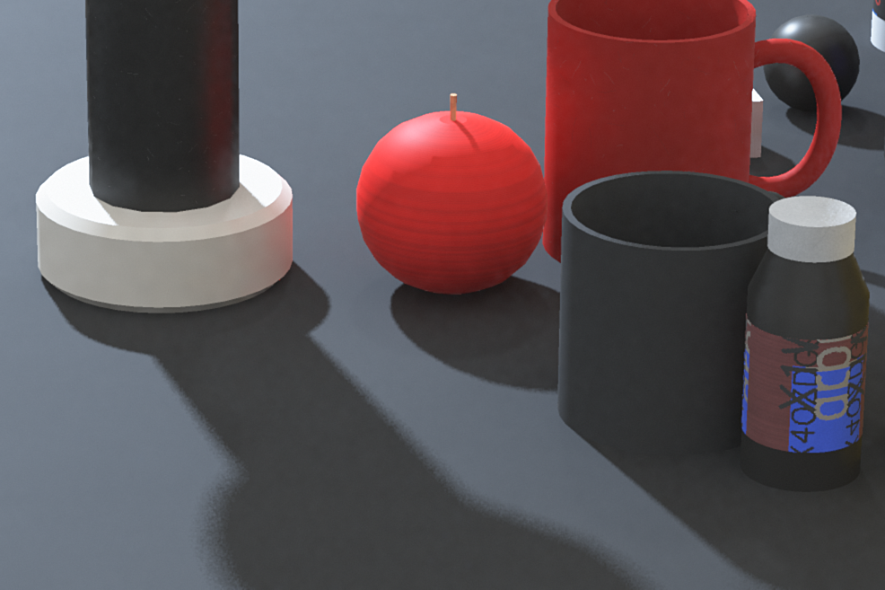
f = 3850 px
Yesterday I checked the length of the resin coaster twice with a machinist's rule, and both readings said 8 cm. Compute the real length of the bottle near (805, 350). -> 10 cm
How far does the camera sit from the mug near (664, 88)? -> 150 cm
